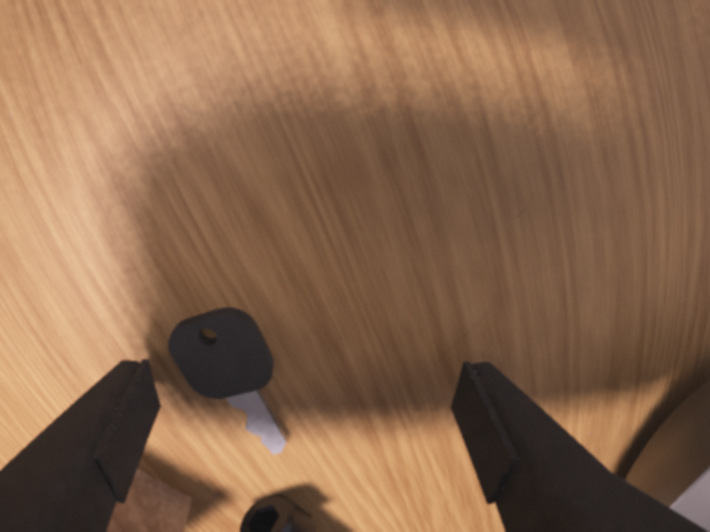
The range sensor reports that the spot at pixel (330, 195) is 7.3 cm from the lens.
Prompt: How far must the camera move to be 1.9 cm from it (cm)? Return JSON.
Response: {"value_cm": 5.4}

